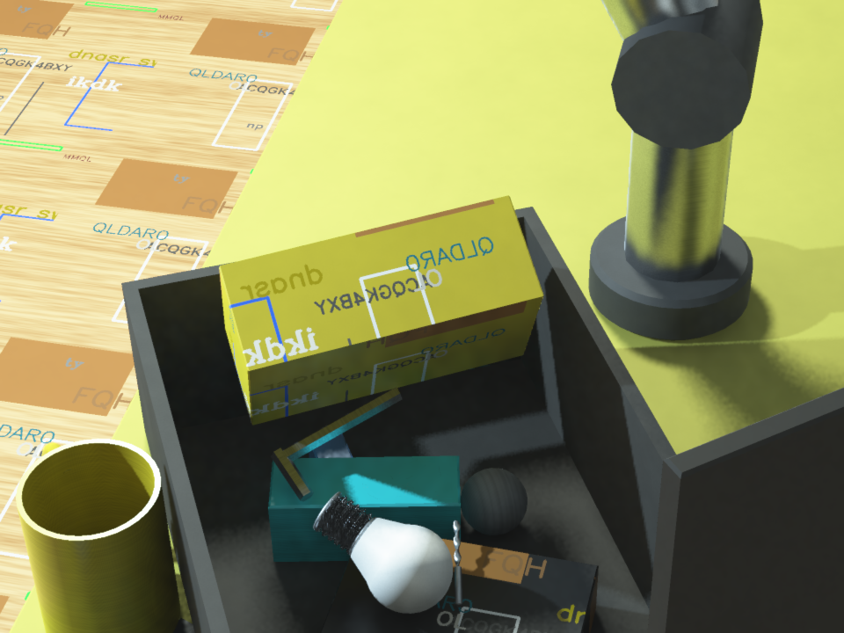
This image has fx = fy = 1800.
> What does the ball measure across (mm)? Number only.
39
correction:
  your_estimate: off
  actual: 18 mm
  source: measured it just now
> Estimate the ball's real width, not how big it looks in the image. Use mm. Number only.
18
